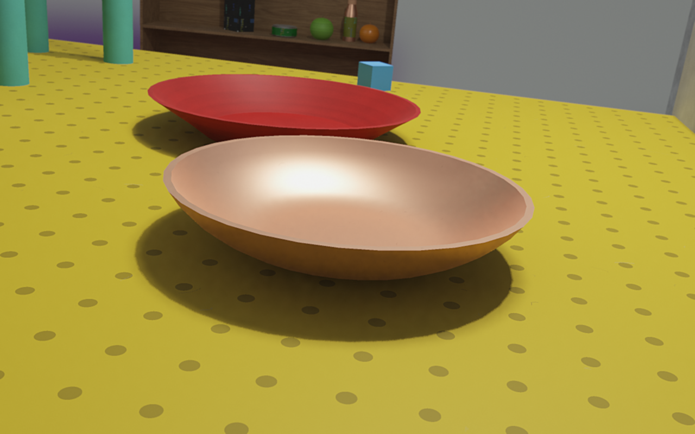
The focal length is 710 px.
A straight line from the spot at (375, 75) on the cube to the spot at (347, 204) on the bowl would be 35 centimeters long.
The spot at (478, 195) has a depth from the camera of 32 centimeters.
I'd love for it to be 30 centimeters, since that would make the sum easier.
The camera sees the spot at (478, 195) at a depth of 32 centimeters.
